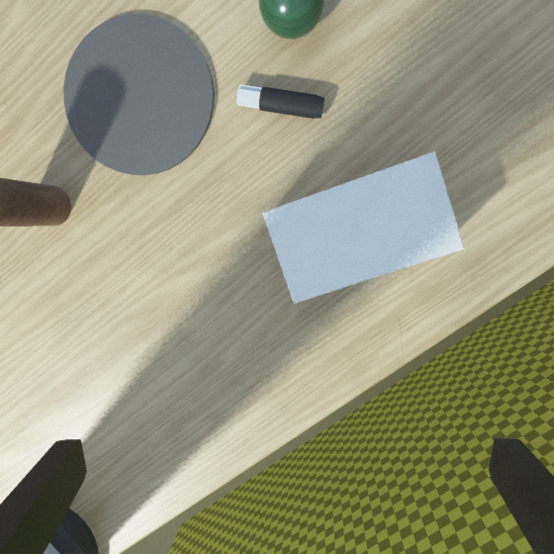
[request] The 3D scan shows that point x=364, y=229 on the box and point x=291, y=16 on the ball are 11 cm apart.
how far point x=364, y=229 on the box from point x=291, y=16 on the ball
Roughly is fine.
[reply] 11 cm
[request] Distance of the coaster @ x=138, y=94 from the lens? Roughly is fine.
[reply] About 25 cm
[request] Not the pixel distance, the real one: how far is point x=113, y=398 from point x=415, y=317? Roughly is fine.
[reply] About 20 cm
